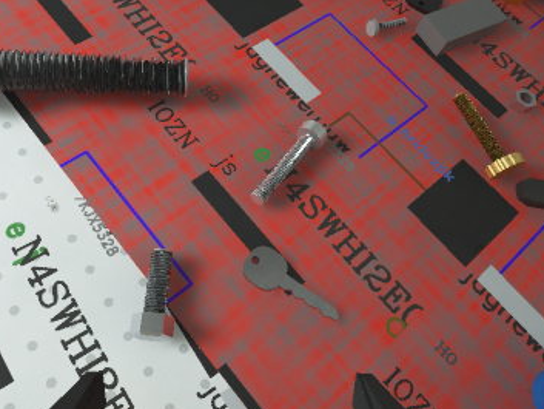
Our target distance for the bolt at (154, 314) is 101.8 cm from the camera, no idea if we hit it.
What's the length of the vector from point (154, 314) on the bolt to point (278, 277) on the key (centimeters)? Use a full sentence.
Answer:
Measured point to point, point (154, 314) on the bolt and point (278, 277) on the key are 6.1 cm apart.
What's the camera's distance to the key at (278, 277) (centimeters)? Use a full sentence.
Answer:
The key at (278, 277) is at a depth of 21.6 cm.
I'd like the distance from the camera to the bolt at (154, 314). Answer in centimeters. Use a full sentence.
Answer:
Measured from the camera, the bolt at (154, 314) is 18.4 cm away.
